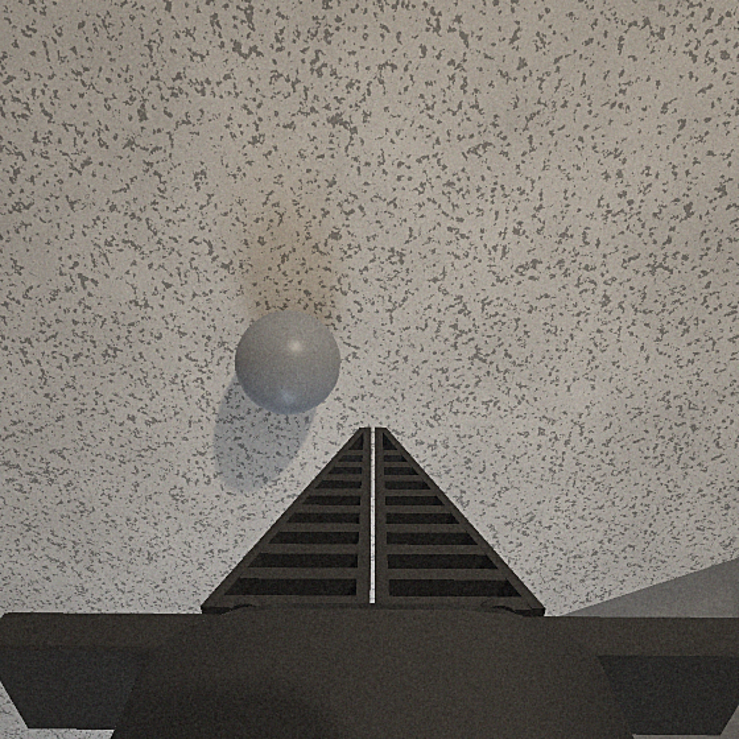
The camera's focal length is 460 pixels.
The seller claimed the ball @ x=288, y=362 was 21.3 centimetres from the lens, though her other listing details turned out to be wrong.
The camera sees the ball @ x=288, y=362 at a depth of 17 centimetres.
